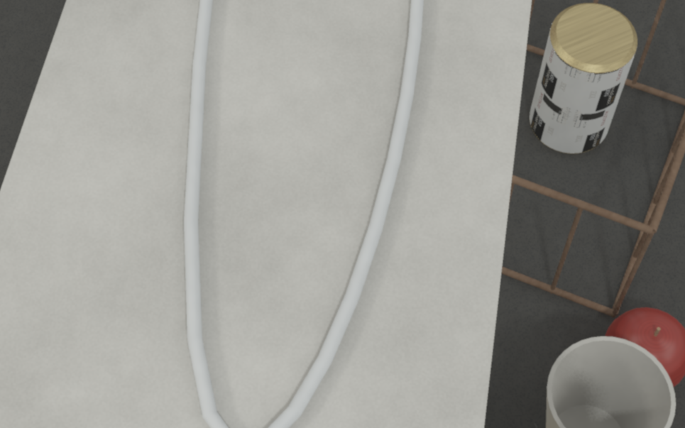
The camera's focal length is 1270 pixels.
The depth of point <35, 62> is 43 in.
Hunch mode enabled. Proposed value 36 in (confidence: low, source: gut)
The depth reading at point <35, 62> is 43 in.
